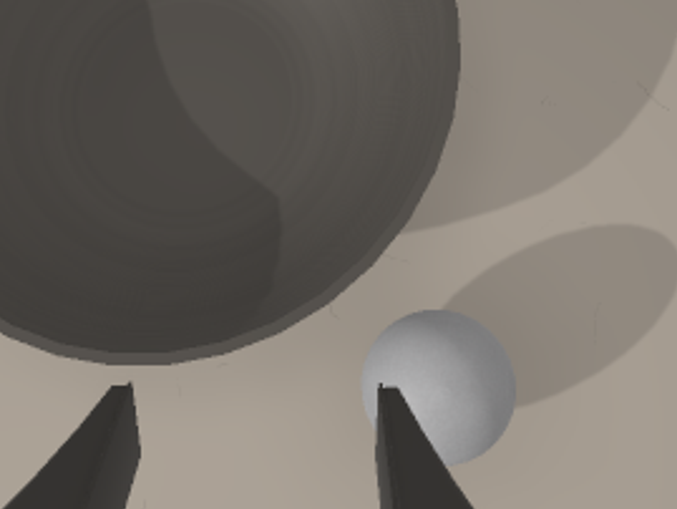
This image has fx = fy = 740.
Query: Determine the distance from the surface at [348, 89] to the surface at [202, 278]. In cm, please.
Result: 7 centimetres.
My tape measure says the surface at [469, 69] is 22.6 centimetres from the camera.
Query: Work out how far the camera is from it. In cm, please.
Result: 22.6 centimetres.
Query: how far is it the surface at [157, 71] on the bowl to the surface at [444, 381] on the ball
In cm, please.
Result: 12.8 centimetres.
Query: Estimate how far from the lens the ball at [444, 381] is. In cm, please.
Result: 17.7 centimetres.
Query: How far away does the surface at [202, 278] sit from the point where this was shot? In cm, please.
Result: 20.5 centimetres.
